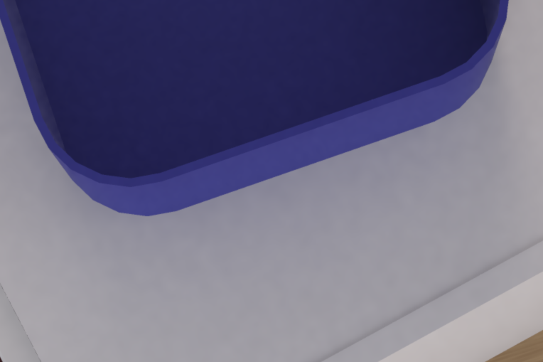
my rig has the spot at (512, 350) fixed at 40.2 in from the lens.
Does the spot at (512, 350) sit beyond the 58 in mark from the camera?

no

